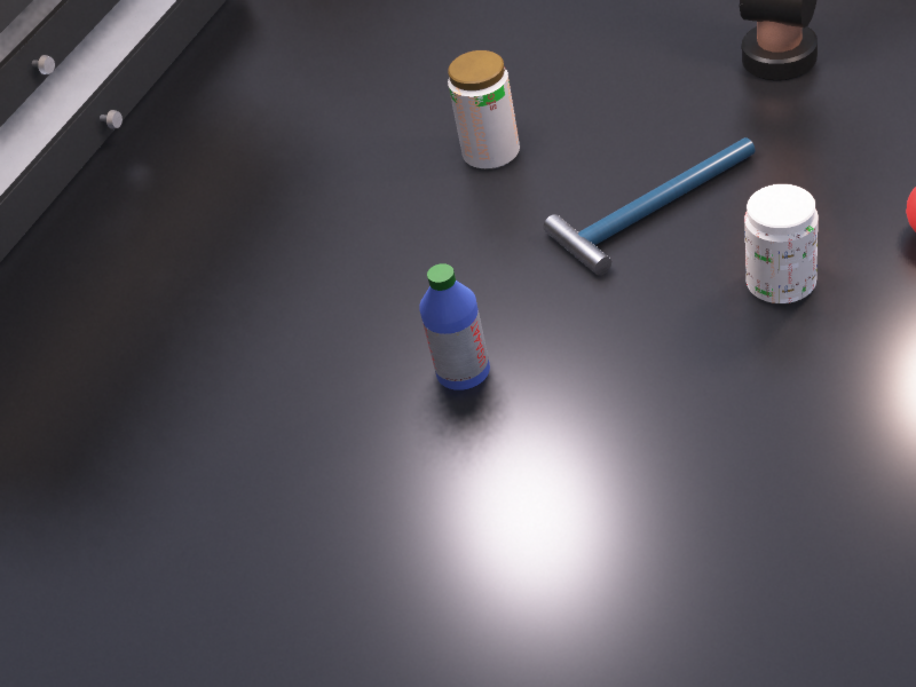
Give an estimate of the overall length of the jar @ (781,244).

Probably 0.14 m.

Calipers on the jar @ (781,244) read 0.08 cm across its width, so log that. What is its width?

I think there's been a mix-up: it looks like 0.08 m, not 0.08 cm.

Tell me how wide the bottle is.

The bottle: about 0.06 m.

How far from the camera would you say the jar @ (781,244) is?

The jar @ (781,244) sits about 1.6 m away.

